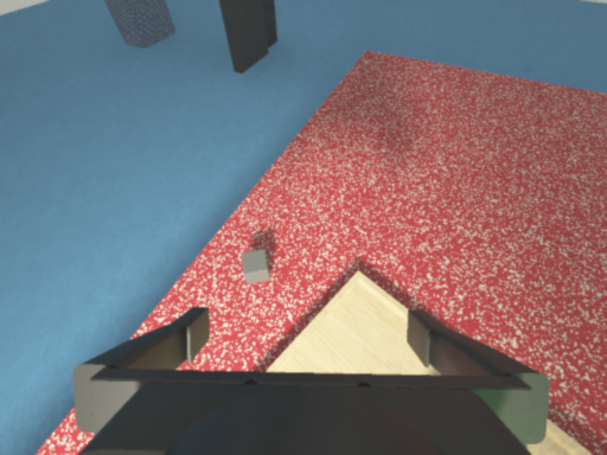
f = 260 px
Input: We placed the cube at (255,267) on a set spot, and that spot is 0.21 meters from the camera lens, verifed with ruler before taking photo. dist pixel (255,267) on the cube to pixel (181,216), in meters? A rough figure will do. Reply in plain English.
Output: From pixel (255,267) on the cube to pixel (181,216) it is 0.71 meters.
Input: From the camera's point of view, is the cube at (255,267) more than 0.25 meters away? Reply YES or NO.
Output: NO
